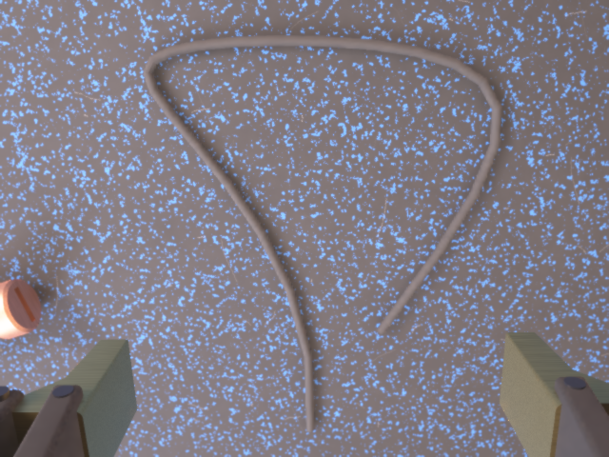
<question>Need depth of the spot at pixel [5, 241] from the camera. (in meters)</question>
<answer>0.308m.</answer>
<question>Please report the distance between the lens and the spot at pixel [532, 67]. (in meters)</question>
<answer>0.274m.</answer>
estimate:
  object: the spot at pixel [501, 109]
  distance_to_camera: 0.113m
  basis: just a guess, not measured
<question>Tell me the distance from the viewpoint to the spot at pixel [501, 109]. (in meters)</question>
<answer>0.277m.</answer>
